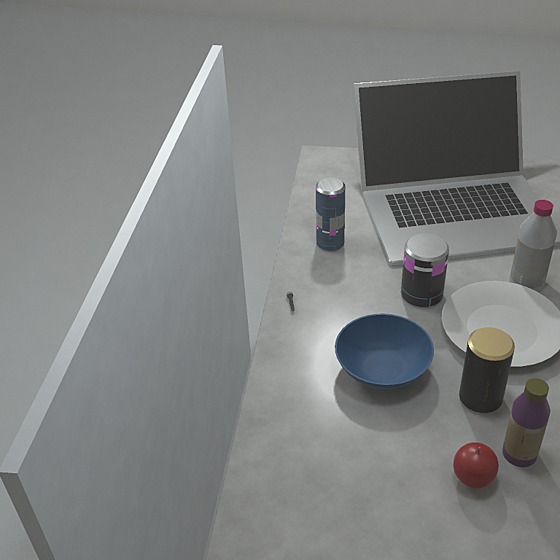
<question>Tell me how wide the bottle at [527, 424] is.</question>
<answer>around 4.8 centimetres</answer>
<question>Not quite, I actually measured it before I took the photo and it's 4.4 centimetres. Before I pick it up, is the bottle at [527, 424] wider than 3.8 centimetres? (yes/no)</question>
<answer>yes</answer>
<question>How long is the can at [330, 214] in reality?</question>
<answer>around 12.7 centimetres</answer>
